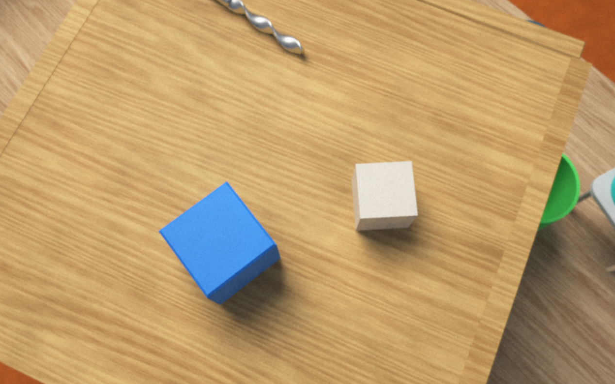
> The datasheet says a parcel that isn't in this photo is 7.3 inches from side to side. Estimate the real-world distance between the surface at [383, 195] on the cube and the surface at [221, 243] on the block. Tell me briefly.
I get 3.5 inches.
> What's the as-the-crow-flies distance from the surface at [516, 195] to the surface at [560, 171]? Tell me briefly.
10.3 inches or so.
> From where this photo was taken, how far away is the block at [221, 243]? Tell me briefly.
Estimated at 10.7 inches.
